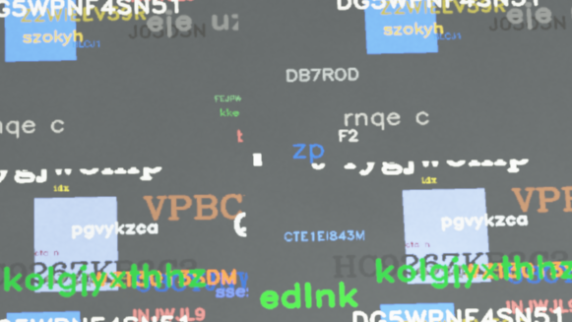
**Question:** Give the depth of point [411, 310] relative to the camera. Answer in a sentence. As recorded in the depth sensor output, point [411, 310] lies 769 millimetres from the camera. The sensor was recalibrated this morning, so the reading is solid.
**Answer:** Measured from the camera, point [411, 310] is 769 millimetres away.

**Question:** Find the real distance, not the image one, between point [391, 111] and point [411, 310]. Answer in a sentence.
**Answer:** Between point [391, 111] and point [411, 310], the distance is 41 millimetres.

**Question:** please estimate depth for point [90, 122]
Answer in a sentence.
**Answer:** Point [90, 122] has a depth from the camera of 786 millimetres.

